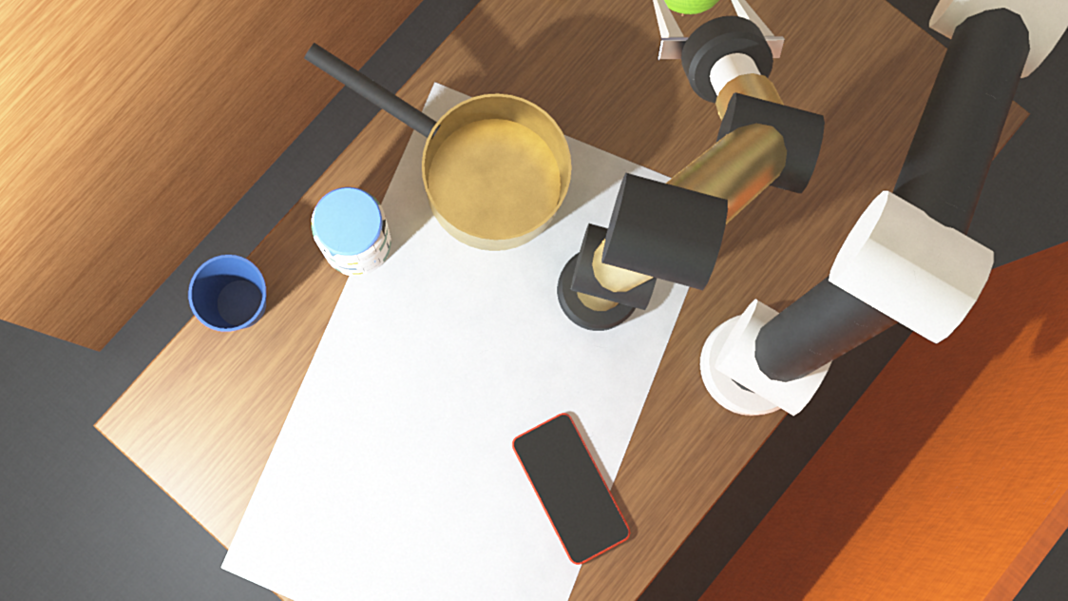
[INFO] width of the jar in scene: 0.08 meters
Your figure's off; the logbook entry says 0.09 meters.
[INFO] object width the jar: 0.09 meters
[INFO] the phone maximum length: 0.18 meters
